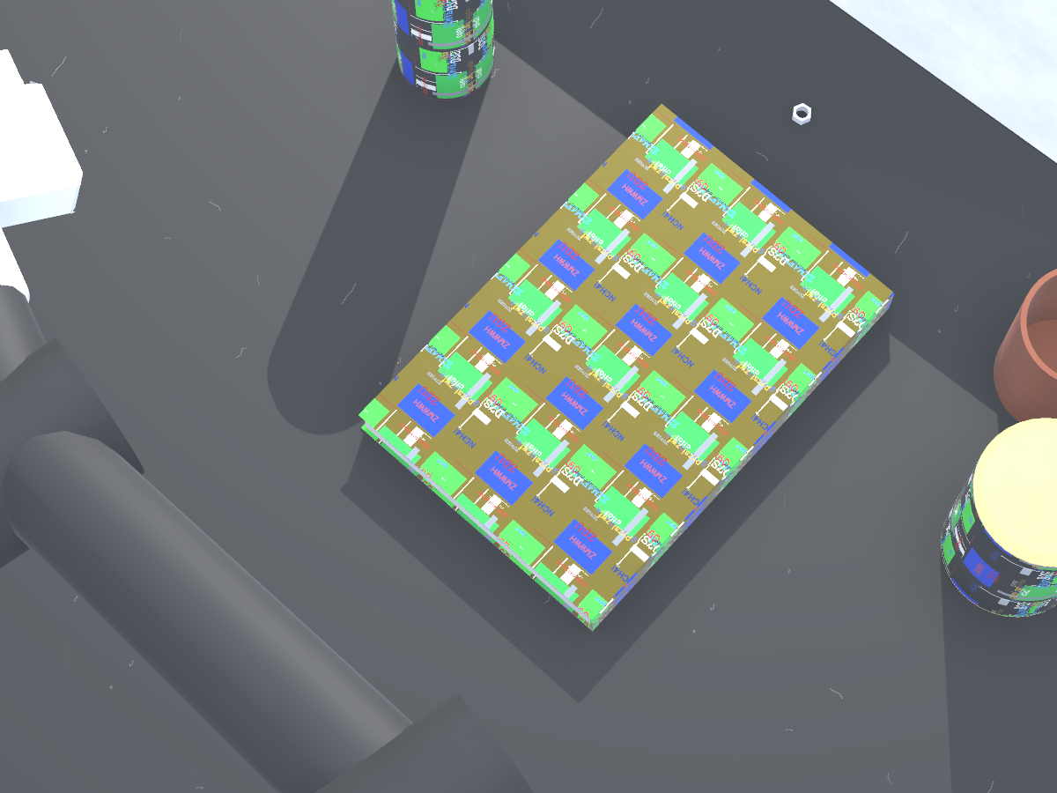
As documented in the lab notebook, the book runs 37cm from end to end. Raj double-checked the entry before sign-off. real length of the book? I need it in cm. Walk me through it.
True size ≈ 37.0 cm (given)
There's nothing to calculate: the length is 37.0 cm.
